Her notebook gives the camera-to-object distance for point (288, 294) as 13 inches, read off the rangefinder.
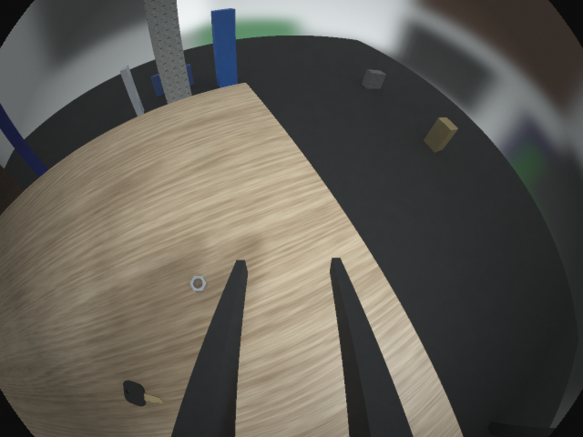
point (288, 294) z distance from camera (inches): 13
